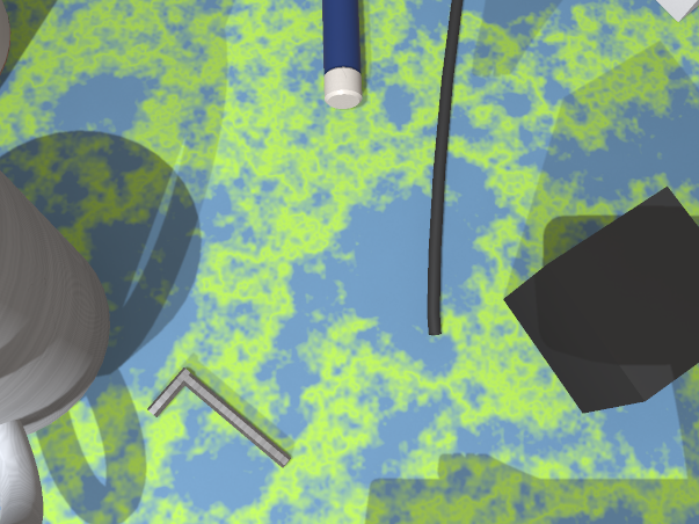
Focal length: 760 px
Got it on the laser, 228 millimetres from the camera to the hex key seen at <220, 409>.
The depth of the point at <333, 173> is 255 millimetres.
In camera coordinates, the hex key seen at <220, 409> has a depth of 228 millimetres.
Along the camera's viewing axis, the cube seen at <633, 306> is 204 millimetres out.
